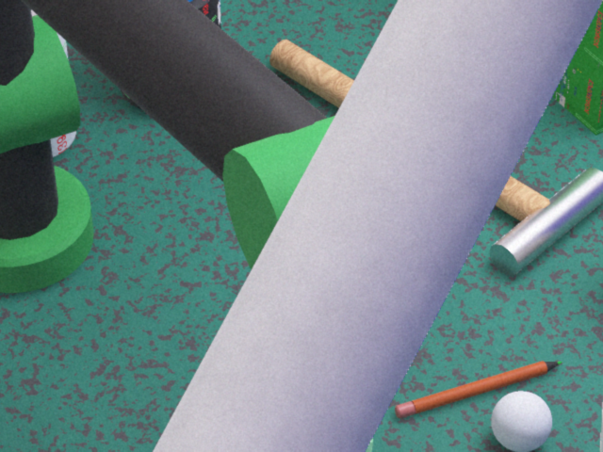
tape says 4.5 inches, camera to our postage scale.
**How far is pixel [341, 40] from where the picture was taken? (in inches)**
60.6

